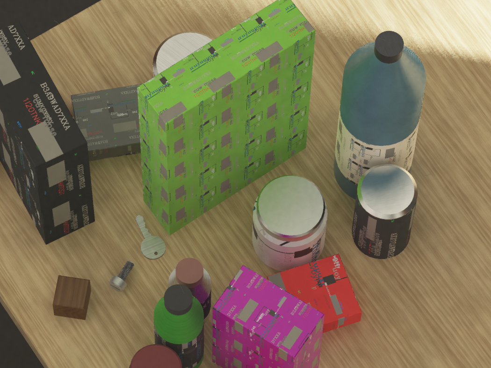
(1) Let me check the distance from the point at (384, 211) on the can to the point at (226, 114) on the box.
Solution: About 0.21 meters
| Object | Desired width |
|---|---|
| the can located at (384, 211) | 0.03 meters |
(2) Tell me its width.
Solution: About 0.06 meters
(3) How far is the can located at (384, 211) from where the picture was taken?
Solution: About 2.83 meters
